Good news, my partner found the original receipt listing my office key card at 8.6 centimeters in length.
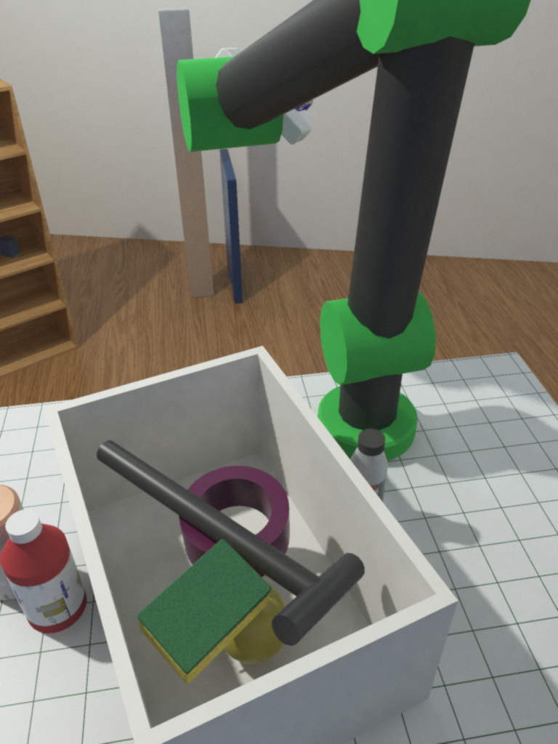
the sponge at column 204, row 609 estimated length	10 centimeters
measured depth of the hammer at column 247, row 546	57 centimeters
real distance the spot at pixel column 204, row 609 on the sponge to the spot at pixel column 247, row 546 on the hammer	7 centimeters
